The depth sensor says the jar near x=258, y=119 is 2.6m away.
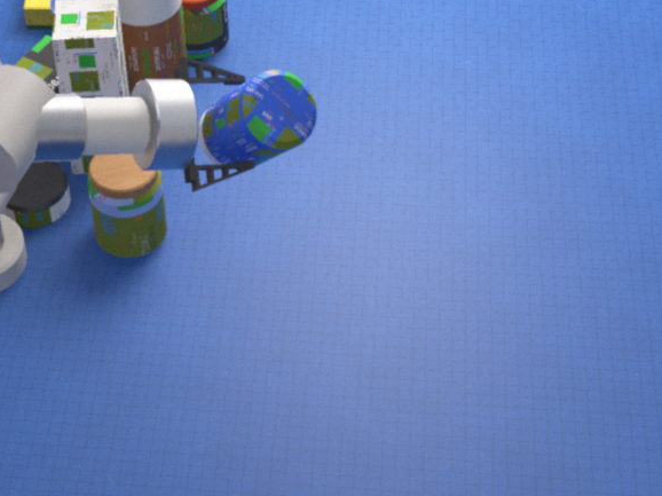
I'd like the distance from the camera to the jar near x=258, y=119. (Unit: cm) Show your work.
Distance ≈ 260.0 cm (from the question)
No estimate is needed, so the answer is 260.0 cm.
